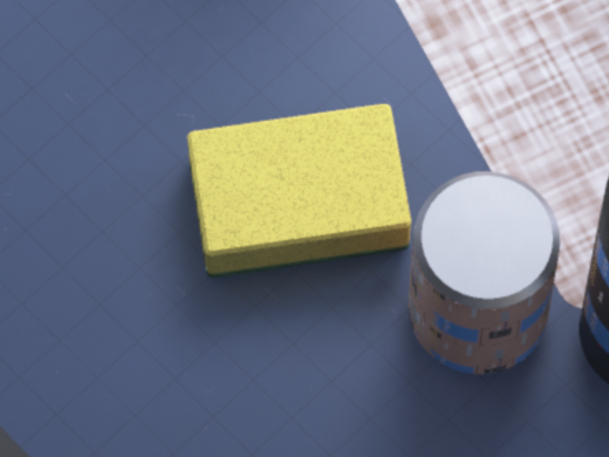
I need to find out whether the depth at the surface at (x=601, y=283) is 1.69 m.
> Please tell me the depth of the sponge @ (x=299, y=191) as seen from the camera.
Roughly 2.06 m.
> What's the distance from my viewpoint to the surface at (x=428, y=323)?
Roughly 2.02 m.
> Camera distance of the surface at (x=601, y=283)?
Roughly 1.96 m.
